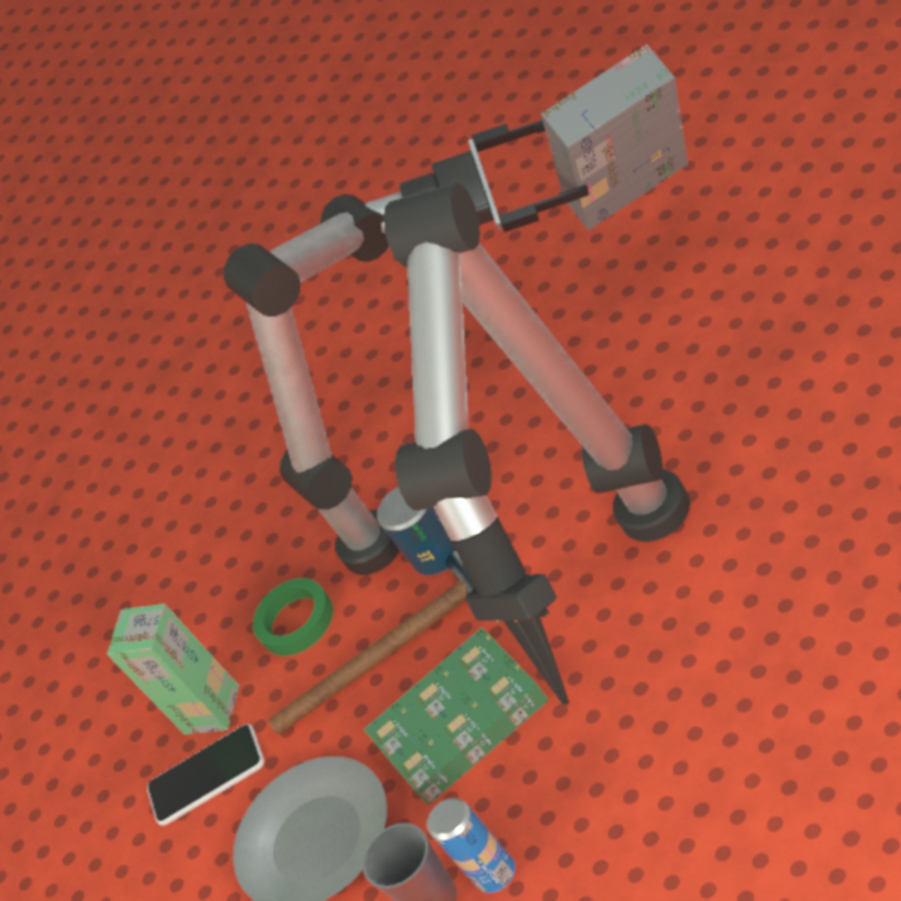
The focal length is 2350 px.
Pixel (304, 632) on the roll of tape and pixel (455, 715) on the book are 0.3 meters apart.
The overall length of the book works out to 0.2 meters.
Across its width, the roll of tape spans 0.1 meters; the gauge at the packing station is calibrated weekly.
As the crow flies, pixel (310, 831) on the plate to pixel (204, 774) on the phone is 0.2 meters.
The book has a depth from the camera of 2.6 meters.
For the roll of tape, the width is 0.1 meters.
